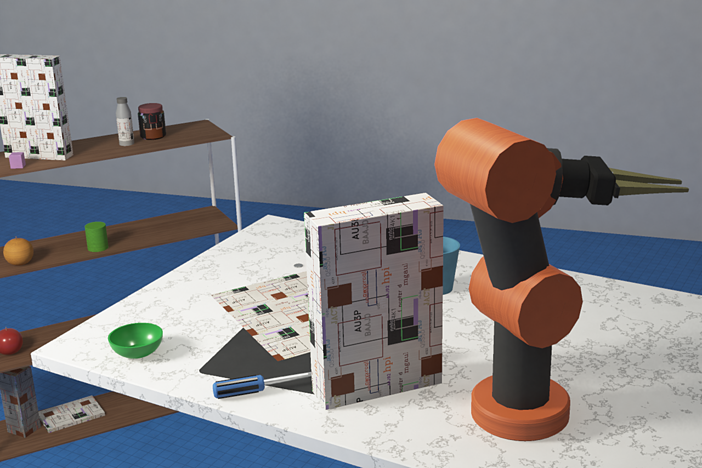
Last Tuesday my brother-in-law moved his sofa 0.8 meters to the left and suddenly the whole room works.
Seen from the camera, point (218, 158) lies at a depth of 5.07 meters.
